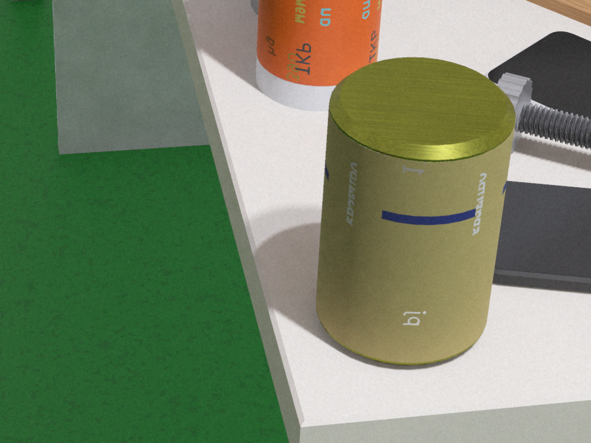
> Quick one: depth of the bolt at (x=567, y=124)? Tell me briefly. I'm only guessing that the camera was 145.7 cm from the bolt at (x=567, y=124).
Somewhere near 83 cm.
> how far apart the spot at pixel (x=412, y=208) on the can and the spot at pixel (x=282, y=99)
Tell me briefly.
Approximately 22.6 cm.
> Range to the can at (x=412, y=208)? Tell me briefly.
Somewhere near 66.4 cm.
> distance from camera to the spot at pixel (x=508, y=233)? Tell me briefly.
Somewhere near 78.1 cm.
